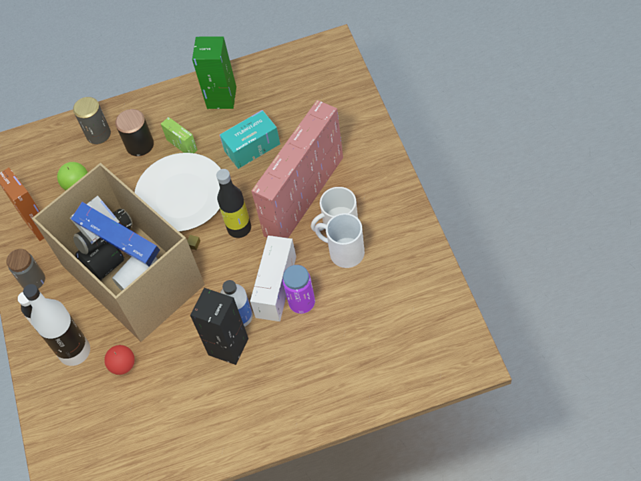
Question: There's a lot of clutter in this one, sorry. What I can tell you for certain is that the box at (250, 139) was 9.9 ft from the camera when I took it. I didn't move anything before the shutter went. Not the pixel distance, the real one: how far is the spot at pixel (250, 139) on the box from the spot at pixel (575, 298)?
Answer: 4.6 ft

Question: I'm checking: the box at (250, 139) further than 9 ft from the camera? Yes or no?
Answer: yes

